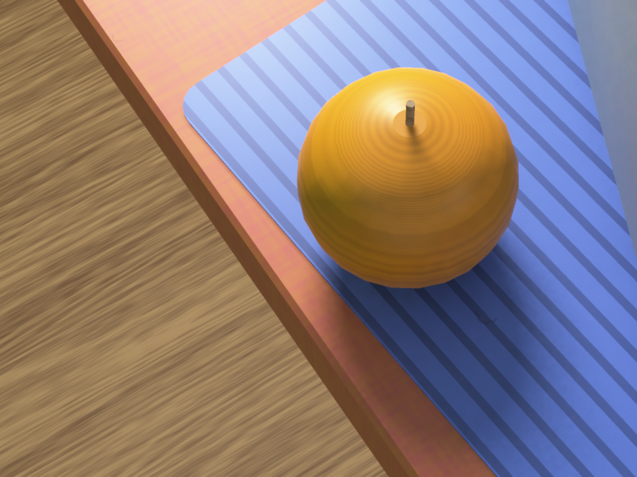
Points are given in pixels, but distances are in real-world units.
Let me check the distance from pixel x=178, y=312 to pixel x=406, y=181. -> 0.951 metres
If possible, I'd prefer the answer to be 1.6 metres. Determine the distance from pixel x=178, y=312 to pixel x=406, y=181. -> 0.951 metres
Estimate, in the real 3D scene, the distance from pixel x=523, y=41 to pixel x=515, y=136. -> 0.039 metres
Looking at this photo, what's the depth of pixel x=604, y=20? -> 0.485 metres
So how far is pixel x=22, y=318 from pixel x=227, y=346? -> 0.187 metres
